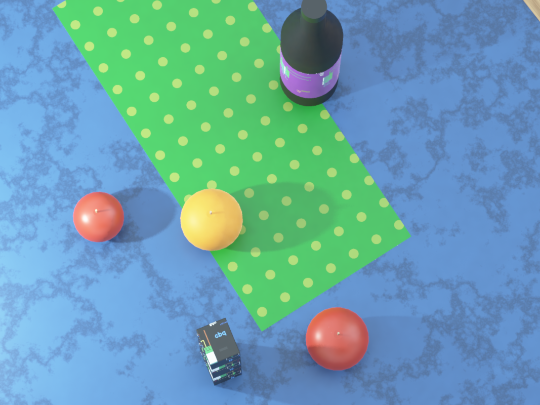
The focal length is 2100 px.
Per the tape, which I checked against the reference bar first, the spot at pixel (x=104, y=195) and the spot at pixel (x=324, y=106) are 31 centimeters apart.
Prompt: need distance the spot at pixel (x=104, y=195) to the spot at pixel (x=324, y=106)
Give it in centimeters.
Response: 31 centimeters

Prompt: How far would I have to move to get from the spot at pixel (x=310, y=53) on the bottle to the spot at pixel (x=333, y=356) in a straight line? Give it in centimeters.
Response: 37 centimeters

